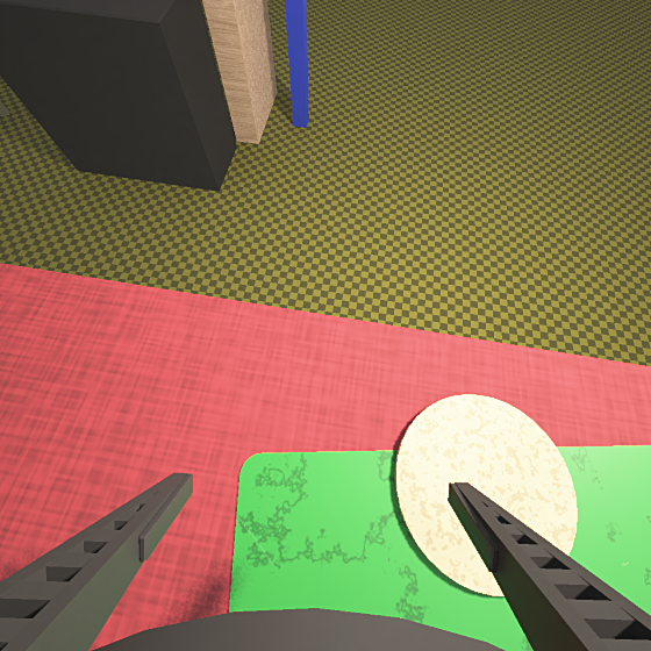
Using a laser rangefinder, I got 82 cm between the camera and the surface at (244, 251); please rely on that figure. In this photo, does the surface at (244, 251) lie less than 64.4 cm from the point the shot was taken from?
No.
